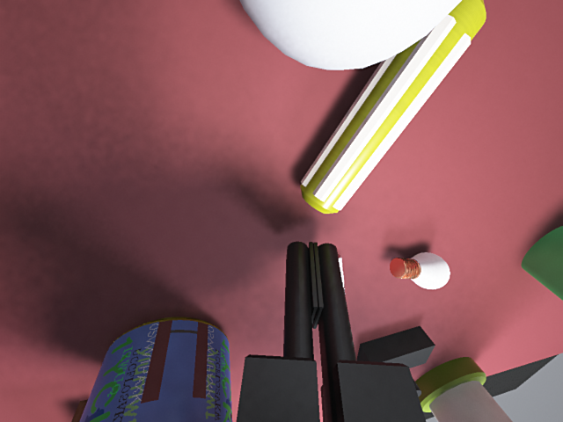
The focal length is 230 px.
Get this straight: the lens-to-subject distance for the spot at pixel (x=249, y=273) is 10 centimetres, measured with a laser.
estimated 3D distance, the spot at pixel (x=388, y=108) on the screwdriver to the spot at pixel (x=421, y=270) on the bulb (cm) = 8.1
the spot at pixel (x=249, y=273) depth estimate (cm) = 10
